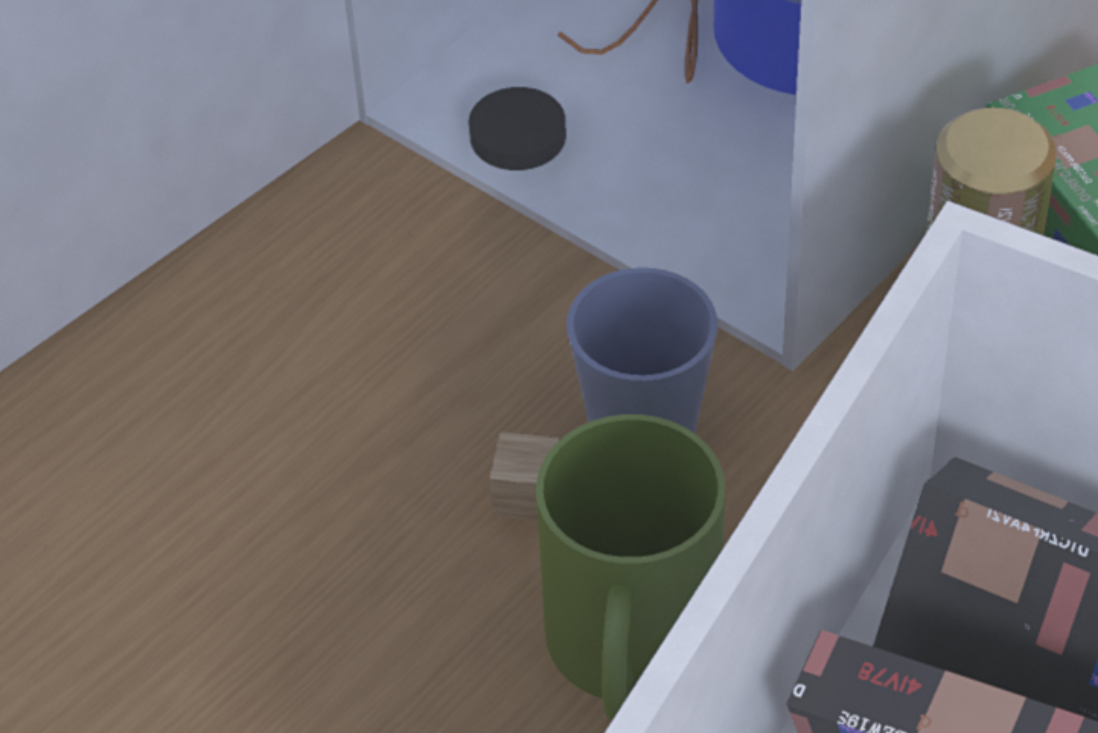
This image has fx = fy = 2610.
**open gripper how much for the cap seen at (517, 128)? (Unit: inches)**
approx. 1.9 in

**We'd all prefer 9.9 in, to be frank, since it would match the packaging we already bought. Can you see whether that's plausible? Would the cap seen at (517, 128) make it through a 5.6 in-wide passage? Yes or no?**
yes

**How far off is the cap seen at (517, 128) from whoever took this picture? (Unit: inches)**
approx. 52.2 in

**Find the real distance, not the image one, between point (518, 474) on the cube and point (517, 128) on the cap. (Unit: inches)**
approx. 9.2 in

